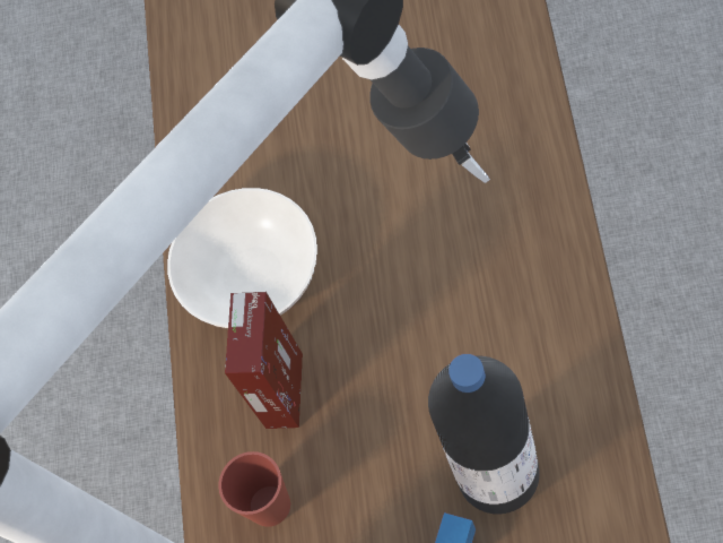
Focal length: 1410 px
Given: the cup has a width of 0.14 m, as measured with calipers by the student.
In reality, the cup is 0.14 m wide.
